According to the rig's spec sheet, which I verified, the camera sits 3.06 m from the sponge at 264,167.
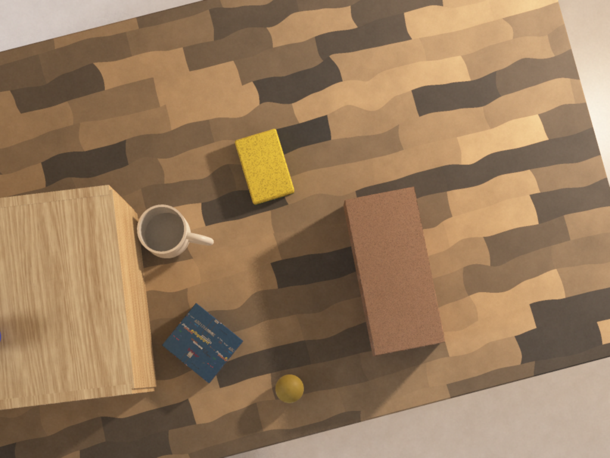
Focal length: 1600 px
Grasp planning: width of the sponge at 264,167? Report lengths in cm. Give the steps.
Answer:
Distance from the camera ≈ 306.0 cm, as given
Endpoints: (244, 173), (285, 160)
Apparent span = √((285 − 244)² + (173 − 160)²) = 43 px
Physical span = distance from the camera × apparent span ÷ focal length = 306.0 × 43 ÷ 1600 = 8.2 cm
